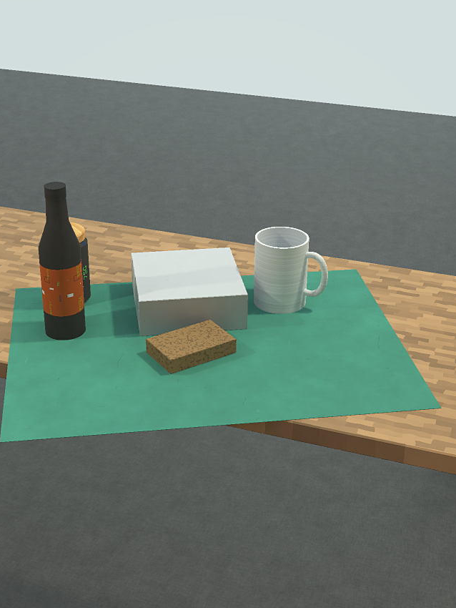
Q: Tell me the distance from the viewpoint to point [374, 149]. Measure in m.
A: approx. 5.12 meters
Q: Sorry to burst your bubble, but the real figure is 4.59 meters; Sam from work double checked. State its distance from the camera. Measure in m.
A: 4.59 meters
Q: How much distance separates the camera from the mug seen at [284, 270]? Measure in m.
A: approx. 1.32 meters
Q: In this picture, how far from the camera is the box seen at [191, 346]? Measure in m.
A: approx. 1.22 meters
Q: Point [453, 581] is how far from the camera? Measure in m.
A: approx. 2.08 meters
